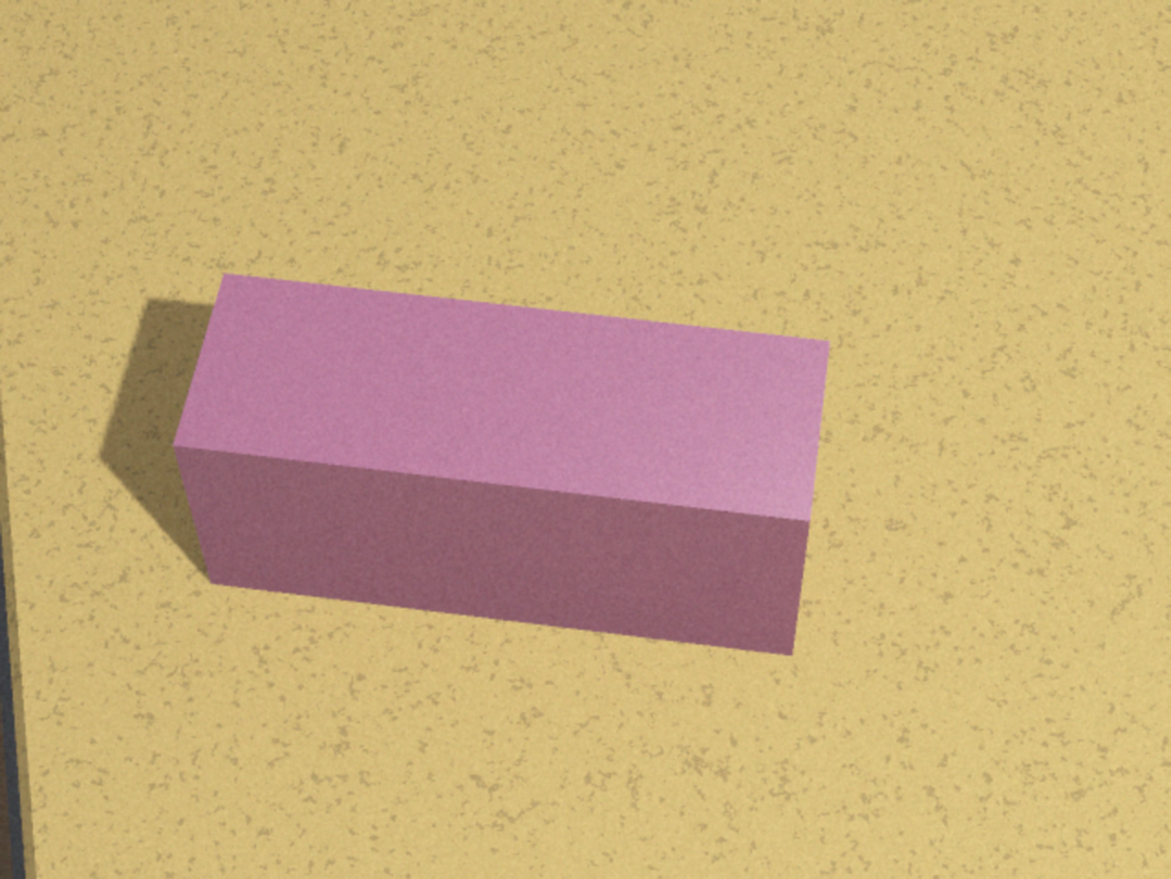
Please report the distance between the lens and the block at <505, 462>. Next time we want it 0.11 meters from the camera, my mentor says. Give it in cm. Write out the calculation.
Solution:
Physical size ≈ 9.6 cm
Endpoints: (180, 424), (810, 498)
Apparent size = √((810 - 180)² + (498 - 424)²) = 634 px
Focal length ≈ 2360 px
Distance from the camera = focal length × physical size / apparent size = 2360 × 9.6 / 634 = 35.7 cm
